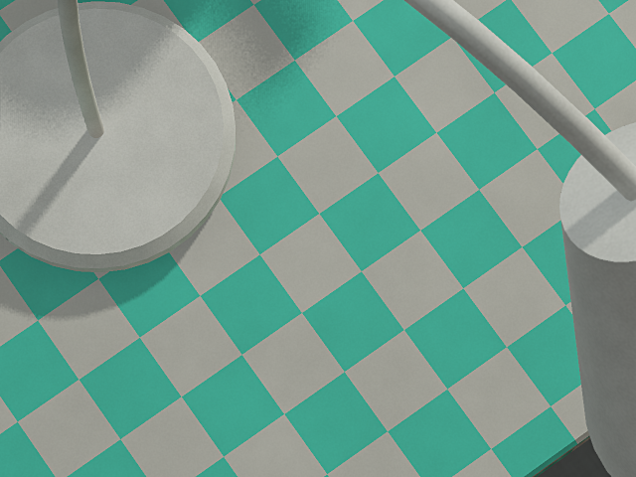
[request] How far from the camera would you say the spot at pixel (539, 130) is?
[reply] roughly 40.1 inches
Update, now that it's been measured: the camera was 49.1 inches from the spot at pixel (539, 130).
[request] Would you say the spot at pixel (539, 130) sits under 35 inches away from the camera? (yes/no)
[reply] no
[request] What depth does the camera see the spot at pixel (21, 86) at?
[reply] roughly 48.4 inches
